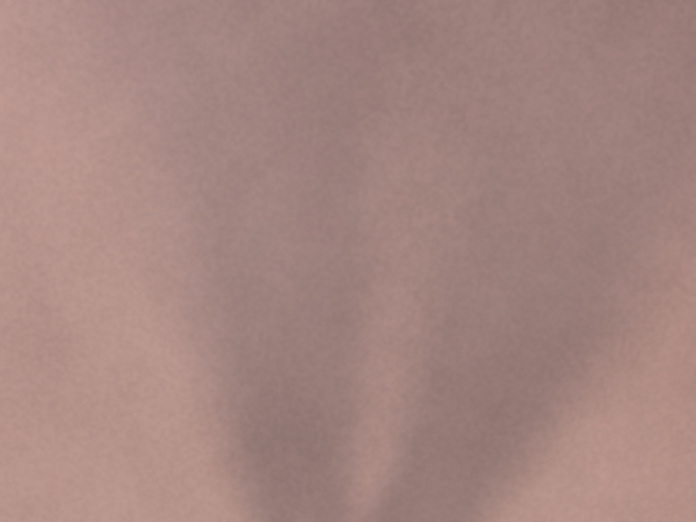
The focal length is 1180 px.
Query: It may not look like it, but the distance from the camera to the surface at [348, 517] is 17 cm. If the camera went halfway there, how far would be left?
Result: 8.5 cm.
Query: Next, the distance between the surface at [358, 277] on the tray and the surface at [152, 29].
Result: Around 4.3 cm.
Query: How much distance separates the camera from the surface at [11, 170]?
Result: Around 16 cm.
